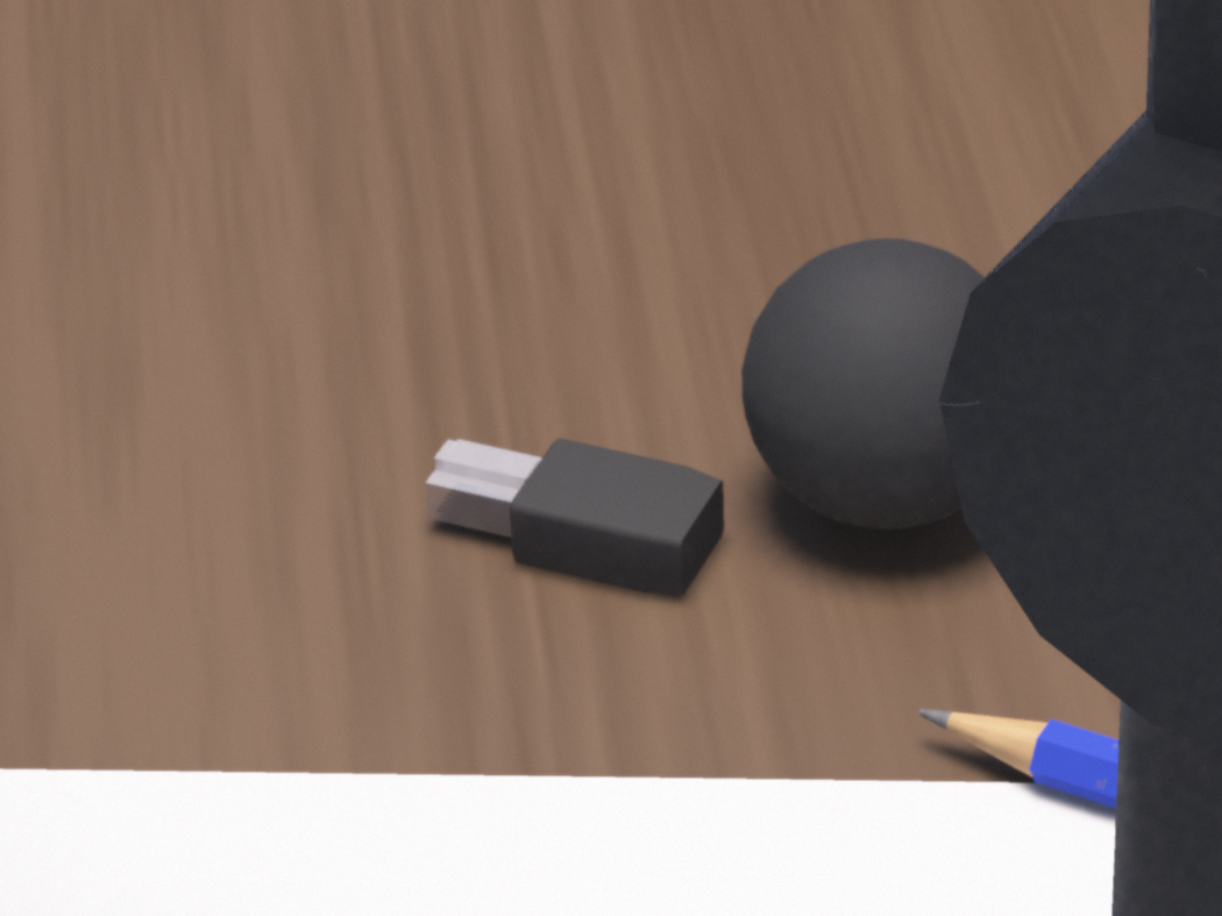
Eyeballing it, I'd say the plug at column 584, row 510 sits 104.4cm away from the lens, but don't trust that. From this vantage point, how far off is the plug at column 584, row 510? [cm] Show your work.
Physical size ≈ 4.4 cm
Edges: (431, 477), (718, 541)
Apparent size = √((718 - 431)² + (541 - 477)²) = 294 px
Focal length ≈ 4680 px
Depth = focal length · physical size / apparent size = 4680 · 4.4 / 294 = 70.0 cm
